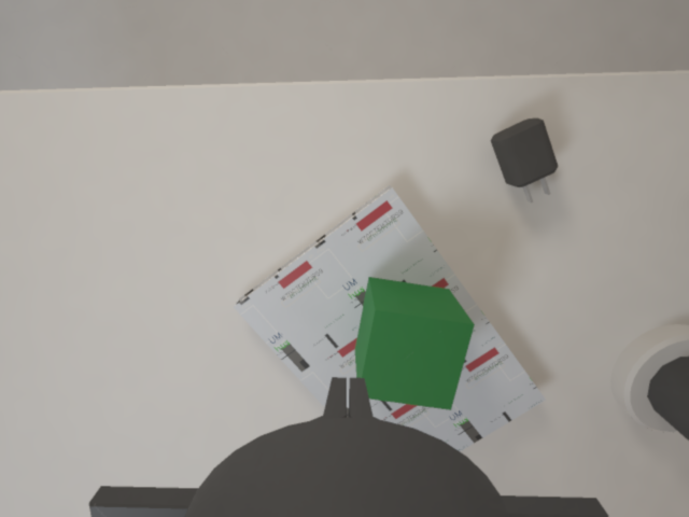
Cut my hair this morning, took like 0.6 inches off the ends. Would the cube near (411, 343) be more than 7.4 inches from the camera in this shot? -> yes
